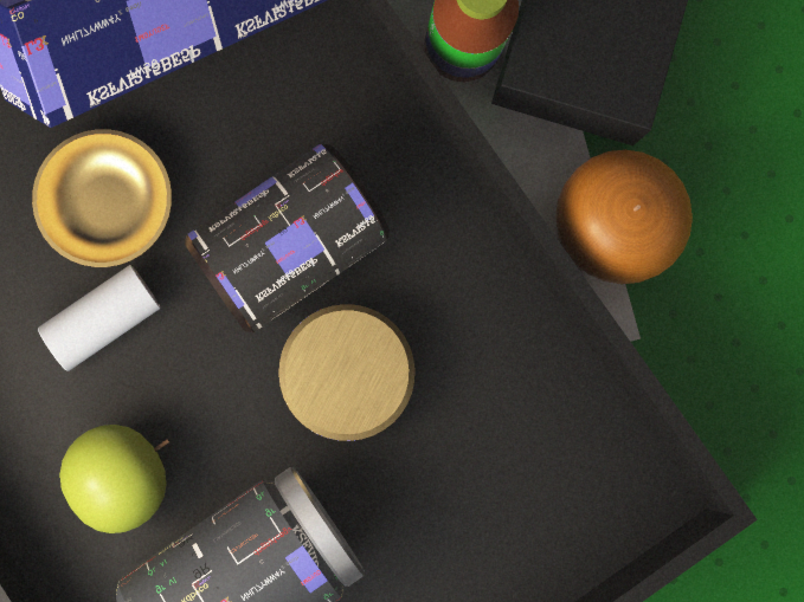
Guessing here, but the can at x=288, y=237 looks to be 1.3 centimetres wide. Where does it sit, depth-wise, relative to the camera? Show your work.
Real size ~ 7.1 cm
Edges: (256, 188), (321, 284)
Size in the image = sqrt((321 - 256)**2 + (284 - 188)**2) = 116 px
Focal length ~ 1630 px
Depth = focal length * real size / size in the image = 1630 * 7.1 / 116 = 99.8 cm
